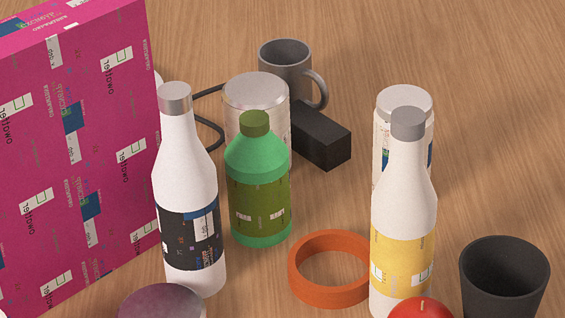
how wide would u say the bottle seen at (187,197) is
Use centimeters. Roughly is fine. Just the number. 6
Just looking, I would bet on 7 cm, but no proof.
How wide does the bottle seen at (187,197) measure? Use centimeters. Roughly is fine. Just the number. 6
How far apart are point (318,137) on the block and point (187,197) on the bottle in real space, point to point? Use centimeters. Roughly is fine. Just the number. 26
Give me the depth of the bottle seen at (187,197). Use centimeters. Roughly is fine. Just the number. 93
